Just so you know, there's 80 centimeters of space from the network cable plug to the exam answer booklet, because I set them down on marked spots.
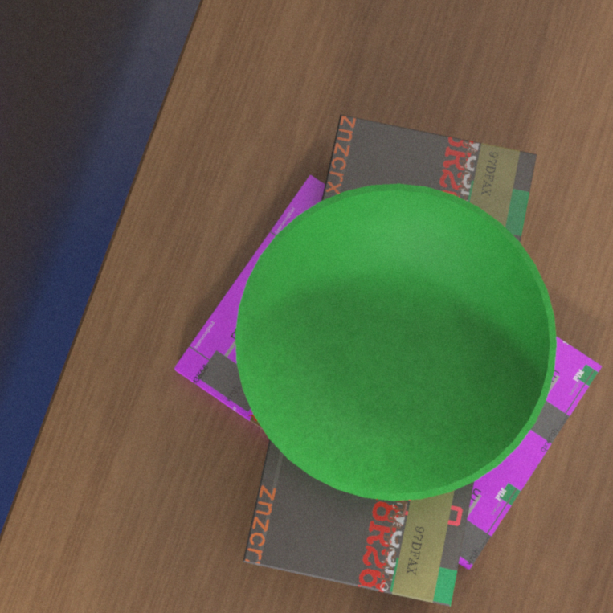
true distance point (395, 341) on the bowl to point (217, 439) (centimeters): 11
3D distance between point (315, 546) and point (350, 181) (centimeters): 17
